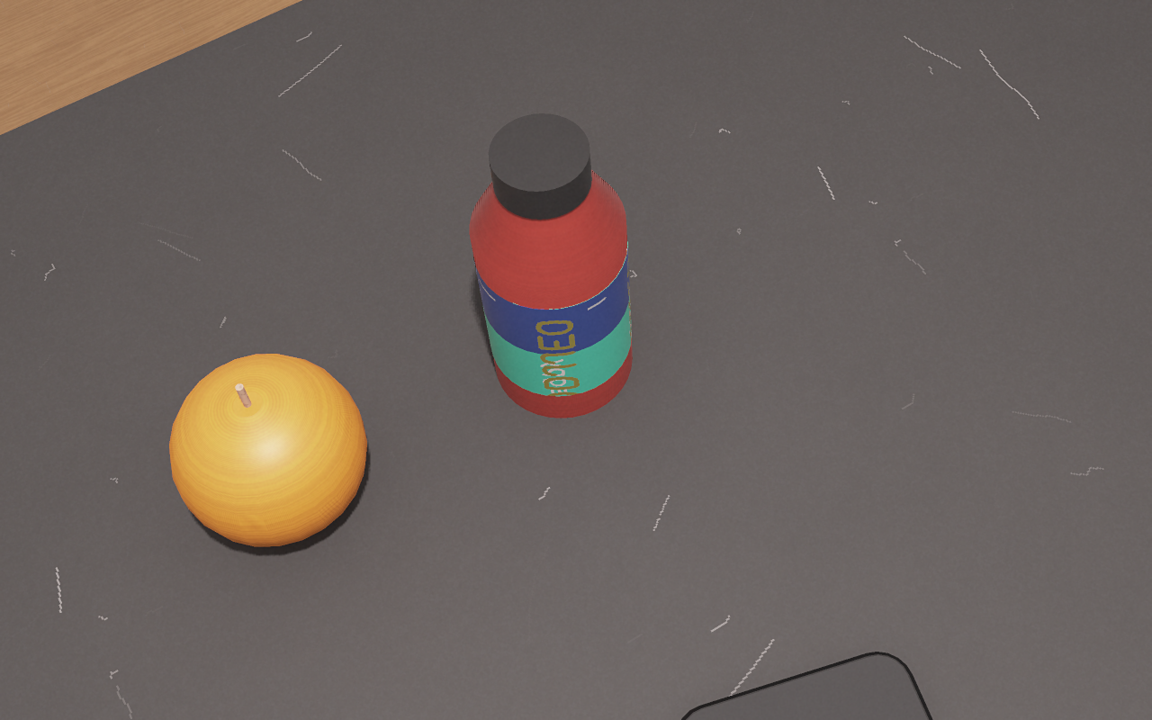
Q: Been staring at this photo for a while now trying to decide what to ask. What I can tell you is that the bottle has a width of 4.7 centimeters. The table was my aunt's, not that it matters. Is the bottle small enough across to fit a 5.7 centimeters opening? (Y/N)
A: Y
